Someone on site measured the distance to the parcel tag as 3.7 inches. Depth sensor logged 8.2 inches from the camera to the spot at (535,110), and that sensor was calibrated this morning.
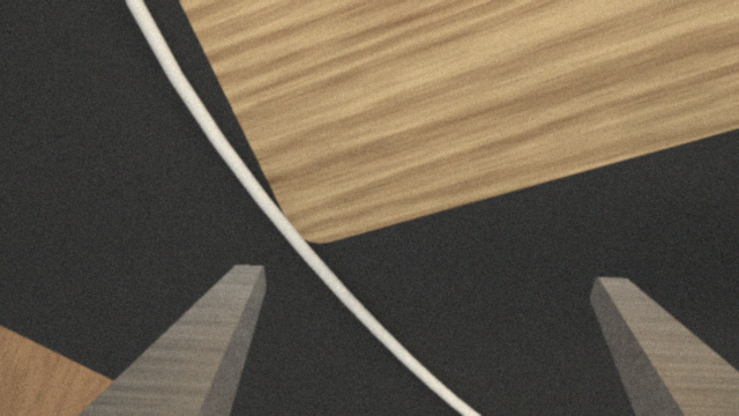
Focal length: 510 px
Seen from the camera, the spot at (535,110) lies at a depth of 8.2 inches.
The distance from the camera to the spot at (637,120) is 8.1 inches.
